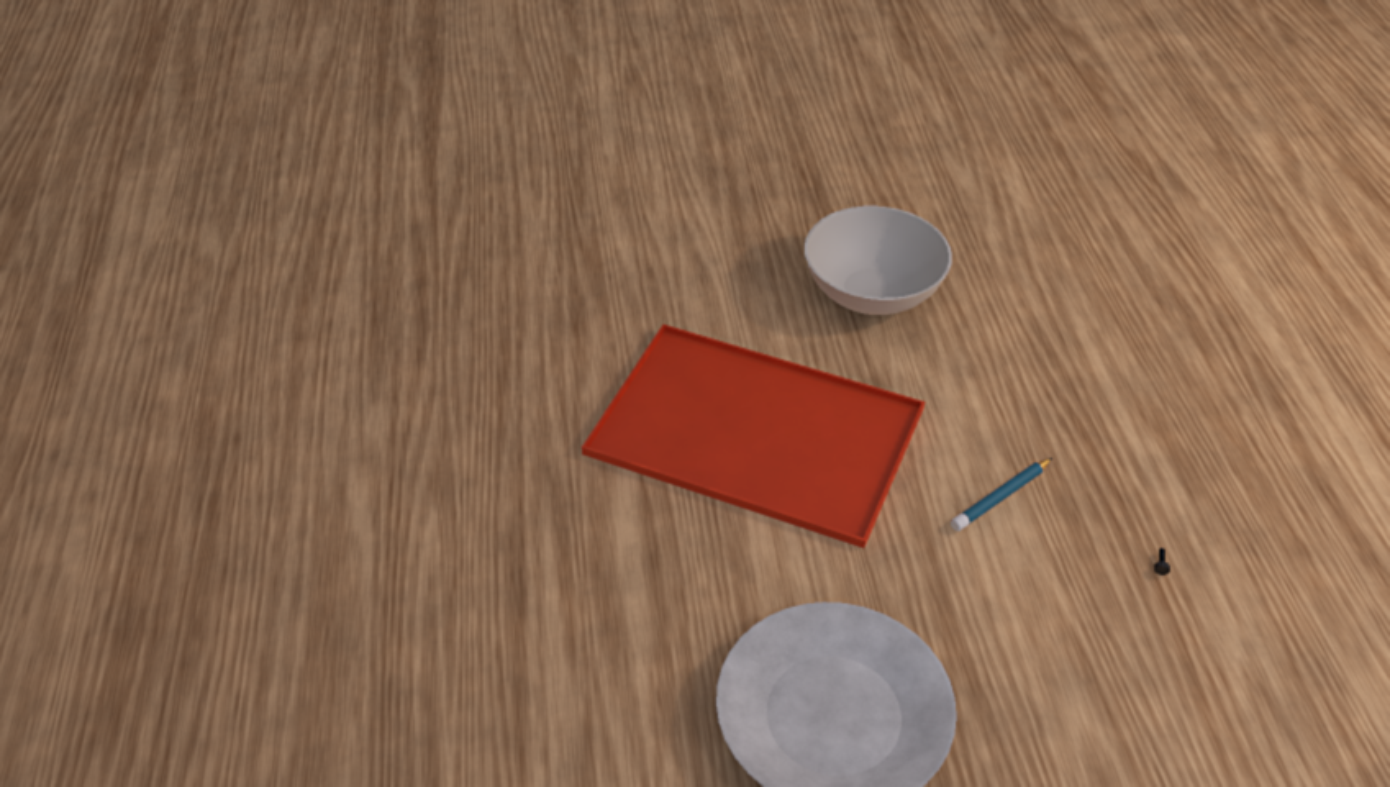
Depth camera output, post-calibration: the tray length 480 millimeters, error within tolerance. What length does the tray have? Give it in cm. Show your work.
True span = 48.0 cm (as stated)
So the length is 48.0 cm.
